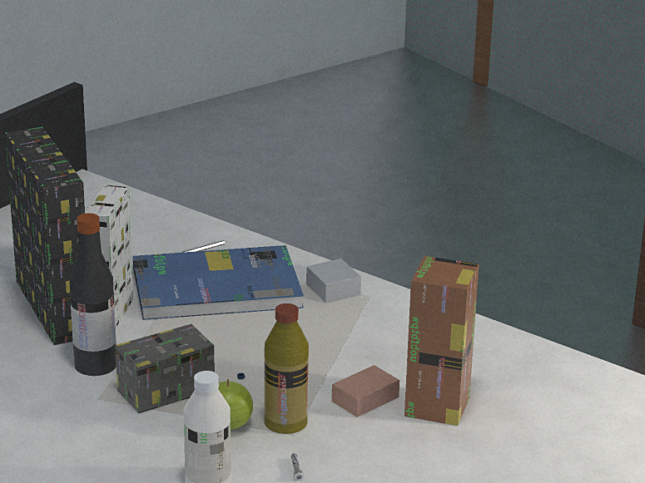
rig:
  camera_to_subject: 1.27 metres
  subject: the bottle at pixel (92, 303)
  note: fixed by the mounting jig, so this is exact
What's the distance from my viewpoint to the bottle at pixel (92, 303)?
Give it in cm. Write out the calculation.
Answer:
Depth ≈ 127.0 cm (from the question)
Answer: 127.0 cm
